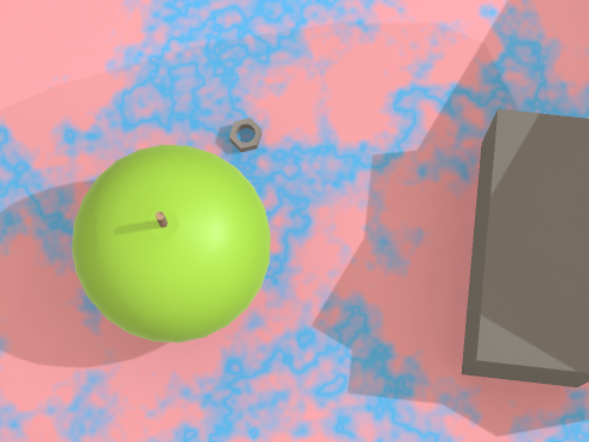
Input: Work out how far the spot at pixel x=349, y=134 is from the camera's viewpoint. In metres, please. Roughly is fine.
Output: 0.46 meters
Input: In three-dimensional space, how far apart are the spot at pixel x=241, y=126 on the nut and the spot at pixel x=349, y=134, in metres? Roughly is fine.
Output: 0.04 meters
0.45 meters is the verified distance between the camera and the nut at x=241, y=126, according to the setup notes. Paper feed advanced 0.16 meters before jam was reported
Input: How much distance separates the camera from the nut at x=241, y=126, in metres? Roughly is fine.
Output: 0.45 meters
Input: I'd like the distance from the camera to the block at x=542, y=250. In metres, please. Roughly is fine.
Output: 0.41 meters
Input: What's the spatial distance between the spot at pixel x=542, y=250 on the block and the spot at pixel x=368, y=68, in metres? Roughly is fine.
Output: 0.09 meters
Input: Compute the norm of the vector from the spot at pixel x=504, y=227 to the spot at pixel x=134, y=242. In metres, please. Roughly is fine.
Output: 0.11 meters
